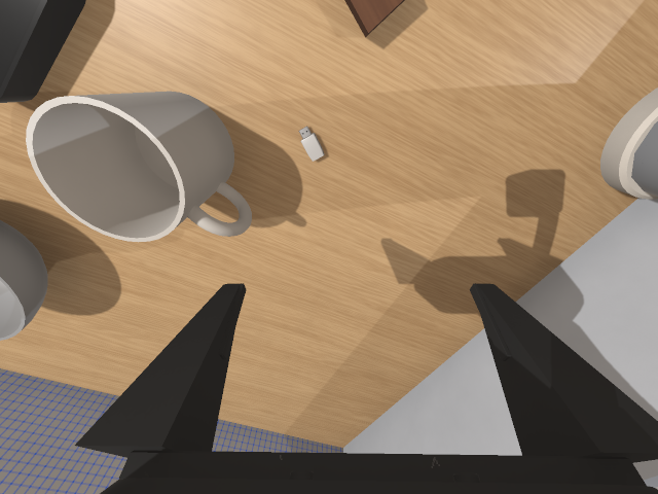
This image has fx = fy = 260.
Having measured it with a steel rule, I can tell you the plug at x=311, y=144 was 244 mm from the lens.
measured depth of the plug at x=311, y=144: 244 mm
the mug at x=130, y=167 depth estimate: 240 mm
